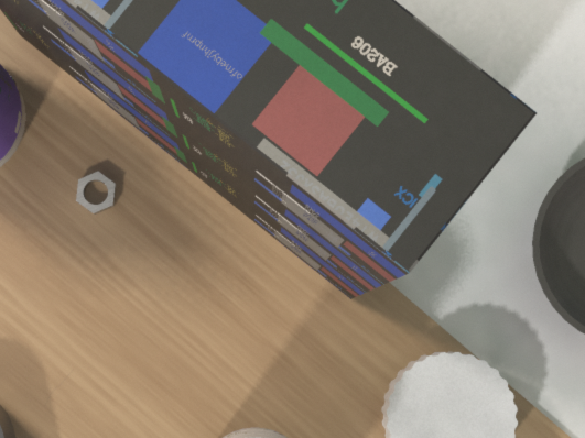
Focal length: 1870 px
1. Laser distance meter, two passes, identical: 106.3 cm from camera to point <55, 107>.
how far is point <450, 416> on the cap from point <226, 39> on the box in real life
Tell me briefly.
40.9 cm
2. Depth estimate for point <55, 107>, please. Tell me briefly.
106.3 cm, going by the figure you gave.
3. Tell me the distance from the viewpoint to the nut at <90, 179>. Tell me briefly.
The camera is 105 cm from the nut at <90, 179>.
